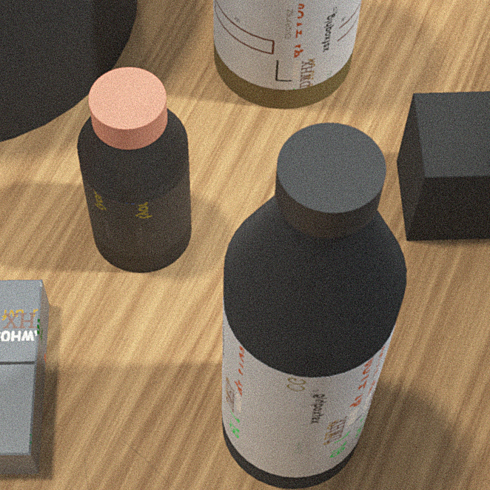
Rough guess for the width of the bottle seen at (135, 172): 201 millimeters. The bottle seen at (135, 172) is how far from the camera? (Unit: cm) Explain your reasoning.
Physical span ≈ 4.4 cm
Edge pixels: (82, 179), (189, 160)
Span in pixels = √((189 - 82)² + (179 - 160)²) = 109 px
Focal length ≈ 1110 px
Depth = focal length · physical span / span in pixels = 1110 · 4.4 / 109 = 44.8 cm
